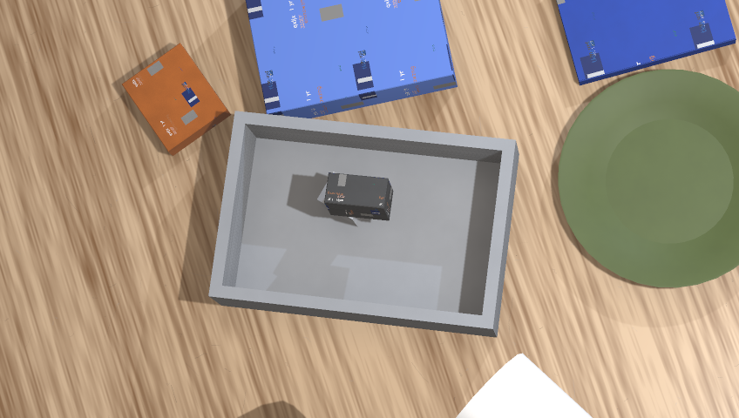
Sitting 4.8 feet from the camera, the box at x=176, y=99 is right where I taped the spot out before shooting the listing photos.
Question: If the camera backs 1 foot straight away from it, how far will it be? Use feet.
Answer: 5.8 feet

